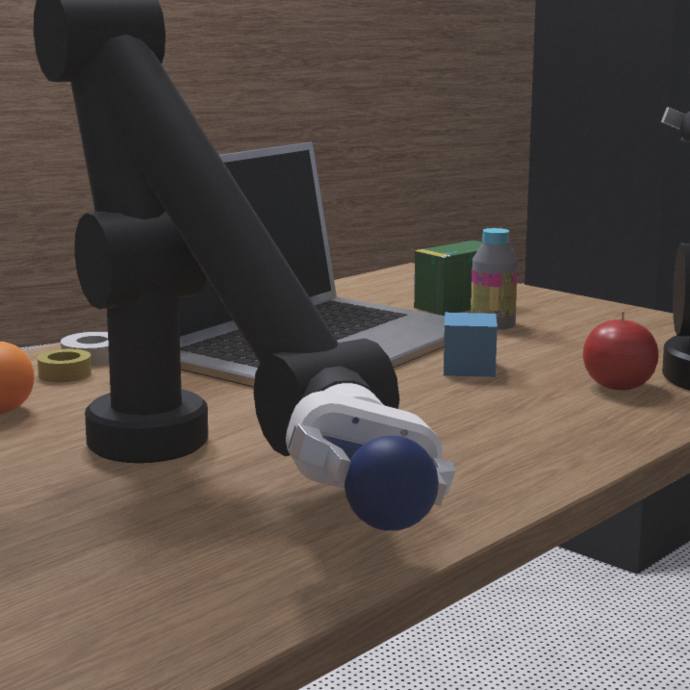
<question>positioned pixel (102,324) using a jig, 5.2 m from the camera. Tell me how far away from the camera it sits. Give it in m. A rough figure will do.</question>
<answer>It's 5.2 m, as stated.</answer>
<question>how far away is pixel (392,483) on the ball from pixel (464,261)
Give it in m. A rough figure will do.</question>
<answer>It comes to 0.93 m.</answer>
